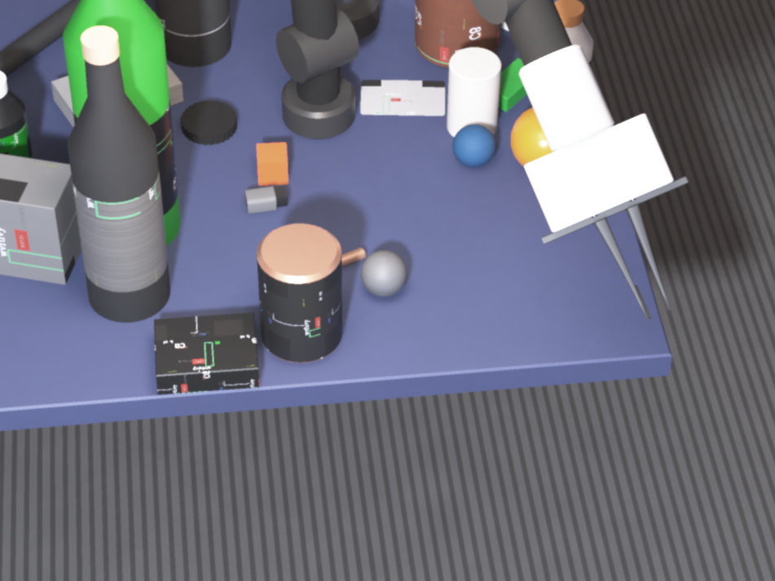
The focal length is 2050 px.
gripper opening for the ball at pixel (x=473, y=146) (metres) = 0.04
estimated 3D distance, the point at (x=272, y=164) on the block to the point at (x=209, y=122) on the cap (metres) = 0.11
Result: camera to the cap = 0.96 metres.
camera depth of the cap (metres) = 0.96
